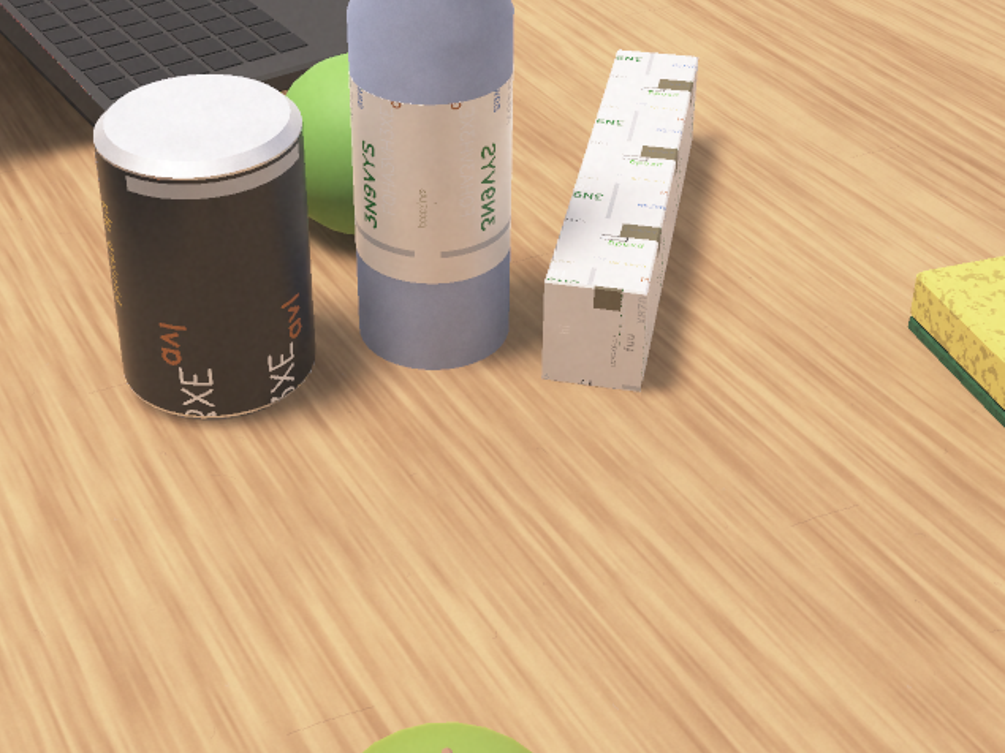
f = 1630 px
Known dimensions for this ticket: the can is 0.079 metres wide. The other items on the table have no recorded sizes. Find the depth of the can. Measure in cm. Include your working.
Physical size = 7.9 cm (given)
Edge pixels: (108, 252), (308, 240)
Size in pixels = √((308 − 108)² + (252 − 240)²) = 200 px
Depth = focal length × physical size ÷ size in pixels = 1630 × 7.9 ÷ 200 = 64.4 cm
